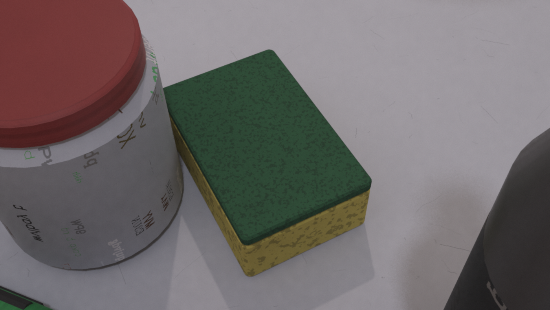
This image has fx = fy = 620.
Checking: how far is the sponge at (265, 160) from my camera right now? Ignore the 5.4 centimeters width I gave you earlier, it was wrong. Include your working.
Actual size ≈ 7.1 cm
Edges: (199, 190), (327, 120)
Size in the image = √((327 - 199)² + (190 - 120)²) = 146 px
Depth = focal length × actual size / size in the image = 620 × 7.1 / 146 = 30.2 cm
